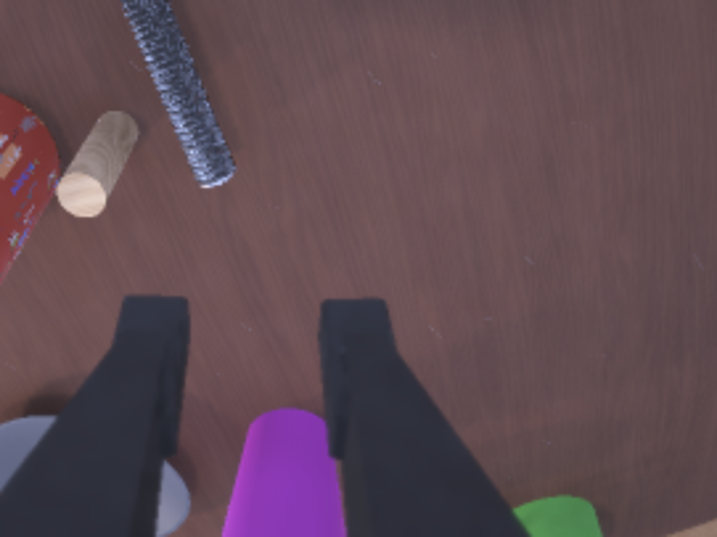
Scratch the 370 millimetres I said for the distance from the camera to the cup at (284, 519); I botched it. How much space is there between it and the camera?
~362 millimetres
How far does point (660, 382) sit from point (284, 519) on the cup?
~260 millimetres
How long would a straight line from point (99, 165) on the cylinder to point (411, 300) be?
~188 millimetres
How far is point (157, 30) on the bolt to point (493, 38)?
~148 millimetres
